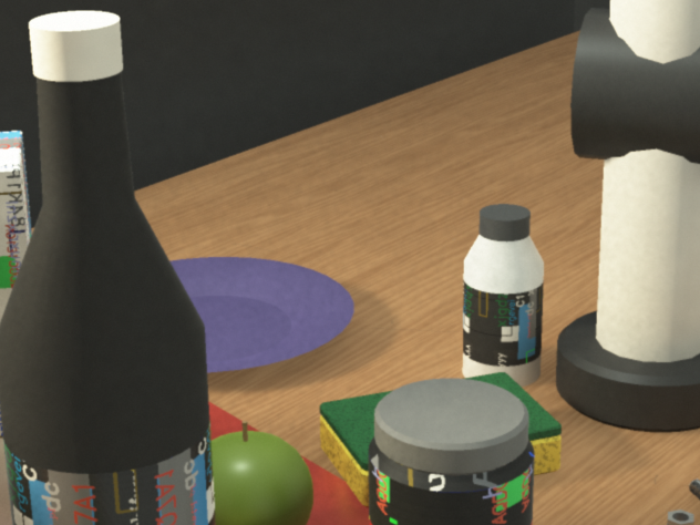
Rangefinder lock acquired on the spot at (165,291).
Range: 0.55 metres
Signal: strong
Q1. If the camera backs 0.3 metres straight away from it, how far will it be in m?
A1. 0.85 metres.

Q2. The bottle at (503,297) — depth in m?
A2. 0.928 metres.

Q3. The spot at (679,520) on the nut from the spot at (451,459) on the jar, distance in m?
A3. 0.198 metres.

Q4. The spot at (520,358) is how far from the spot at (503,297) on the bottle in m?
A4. 0.042 metres.

